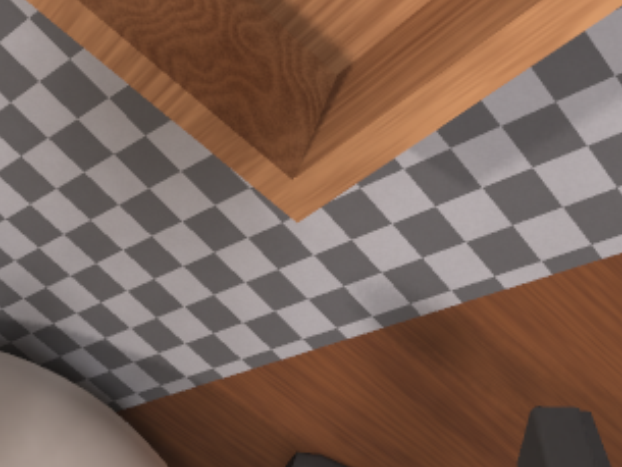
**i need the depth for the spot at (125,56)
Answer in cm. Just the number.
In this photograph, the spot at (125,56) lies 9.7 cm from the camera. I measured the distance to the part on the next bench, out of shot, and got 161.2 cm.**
9.7

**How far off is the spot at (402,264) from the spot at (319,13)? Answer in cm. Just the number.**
5.1

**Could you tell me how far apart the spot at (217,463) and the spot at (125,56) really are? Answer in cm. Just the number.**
14

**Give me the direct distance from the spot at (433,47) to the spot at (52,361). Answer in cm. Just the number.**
13.9

